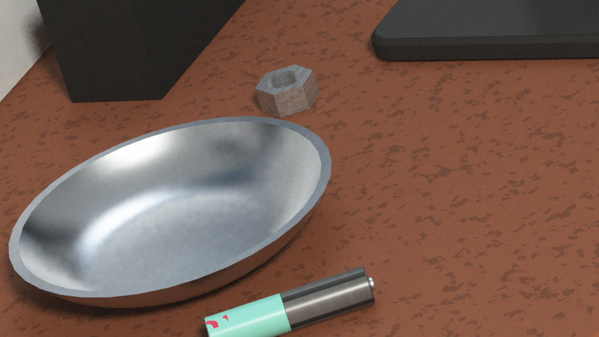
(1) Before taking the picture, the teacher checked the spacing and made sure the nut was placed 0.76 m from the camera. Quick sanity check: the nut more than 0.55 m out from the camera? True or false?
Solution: True
